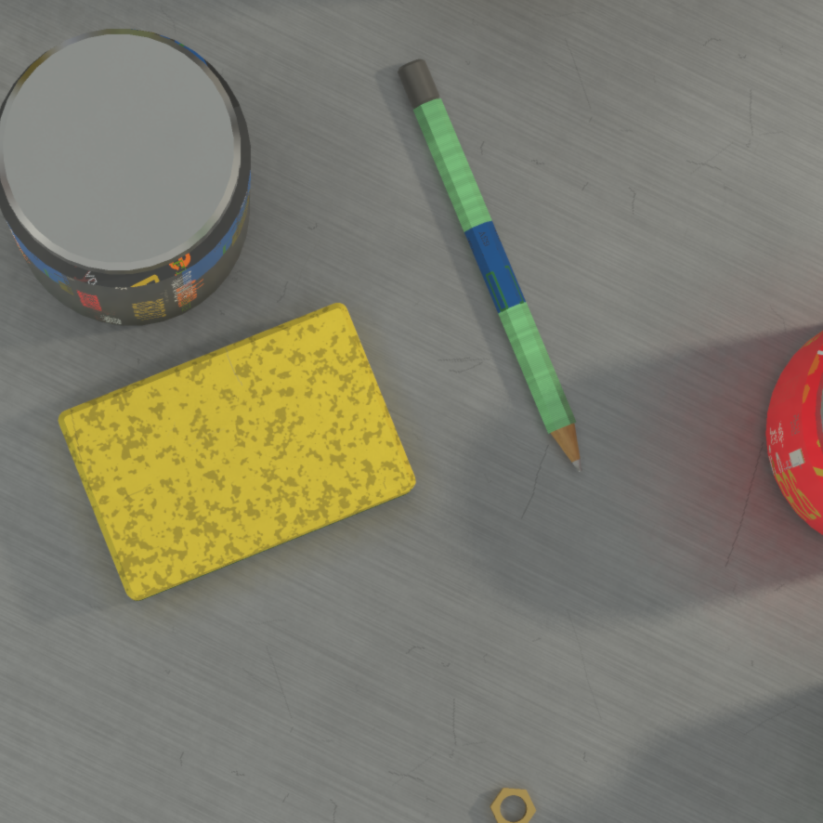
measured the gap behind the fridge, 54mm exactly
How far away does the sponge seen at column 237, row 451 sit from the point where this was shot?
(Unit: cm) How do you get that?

Actual size ≈ 9.9 cm
Edges: (93, 509), (381, 393)
Size in the image = √((381 - 93)² + (509 - 393)²) = 310 px
Focal length ≈ 3860 px
Distance = focal length × actual size / size in the image = 3860 × 9.9 / 310 = 123.3 cm
